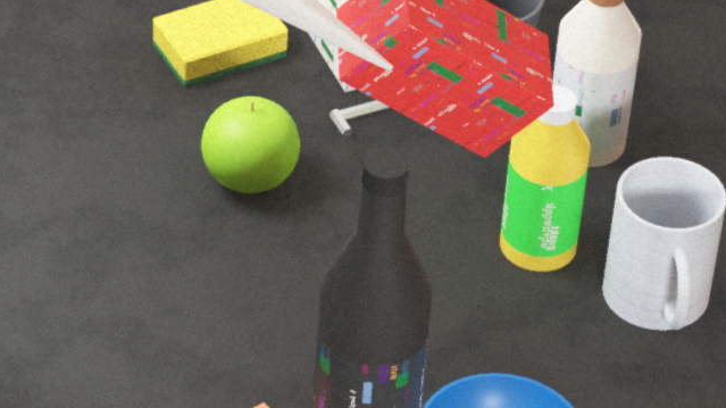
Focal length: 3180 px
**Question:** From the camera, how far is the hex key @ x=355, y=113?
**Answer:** That's 8.4 ft.

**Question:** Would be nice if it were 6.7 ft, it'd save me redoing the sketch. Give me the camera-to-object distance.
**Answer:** Around 8.4 ft.

